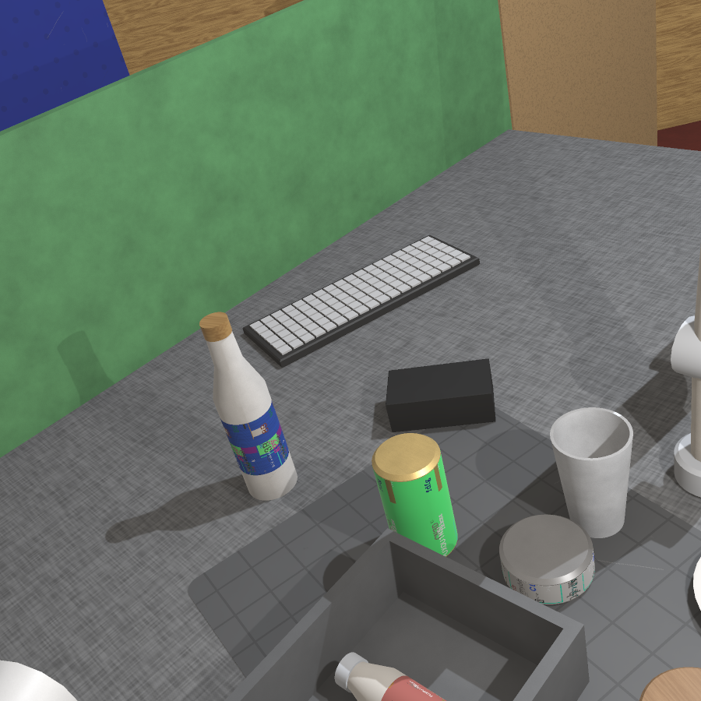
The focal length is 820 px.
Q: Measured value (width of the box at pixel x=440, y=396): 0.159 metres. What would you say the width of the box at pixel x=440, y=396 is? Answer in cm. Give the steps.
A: Actual span ≈ 15.9 cm (as stated)
No estimate is needed, so the answer is 15.9 cm.
